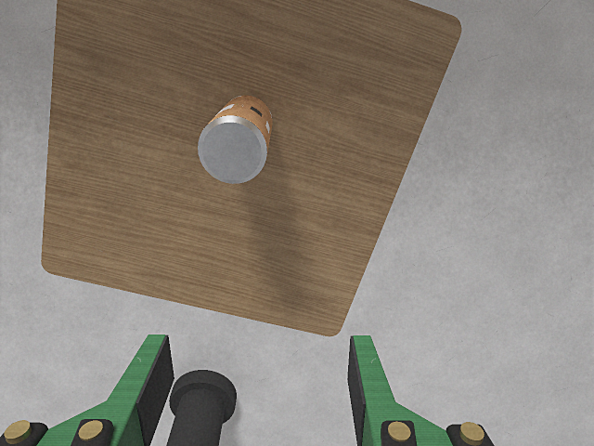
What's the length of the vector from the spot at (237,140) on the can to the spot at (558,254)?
42.6 cm.

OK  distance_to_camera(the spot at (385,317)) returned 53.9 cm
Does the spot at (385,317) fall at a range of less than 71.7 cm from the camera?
Yes.

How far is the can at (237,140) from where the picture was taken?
31.2 cm.

